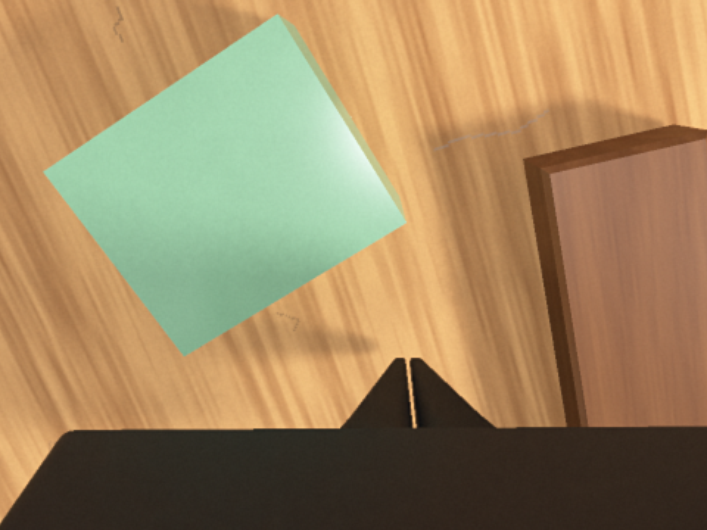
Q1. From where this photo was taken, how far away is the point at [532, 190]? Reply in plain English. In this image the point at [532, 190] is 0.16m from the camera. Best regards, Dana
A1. The distance between the lens and the point at [532, 190] is 0.16m.

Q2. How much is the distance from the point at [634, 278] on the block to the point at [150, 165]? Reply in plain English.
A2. Going straight from the point at [634, 278] on the block to the point at [150, 165] covers 0.111m.

